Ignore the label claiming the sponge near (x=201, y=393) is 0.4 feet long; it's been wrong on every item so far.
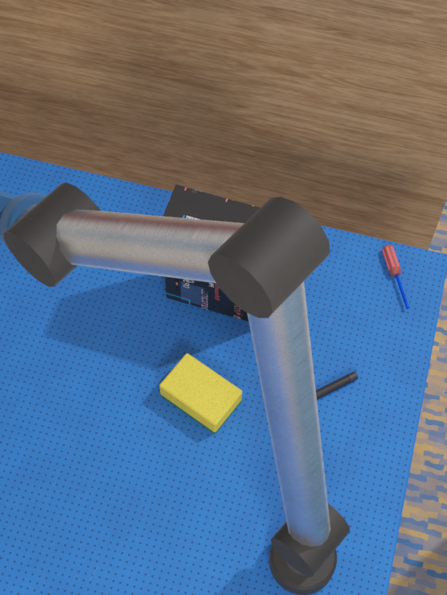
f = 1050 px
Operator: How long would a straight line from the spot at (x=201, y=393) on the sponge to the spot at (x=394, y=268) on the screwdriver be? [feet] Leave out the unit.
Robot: 1.2
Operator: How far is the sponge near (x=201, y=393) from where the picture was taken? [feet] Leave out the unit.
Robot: 4.8
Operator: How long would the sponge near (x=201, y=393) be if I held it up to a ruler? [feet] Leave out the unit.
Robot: 0.3
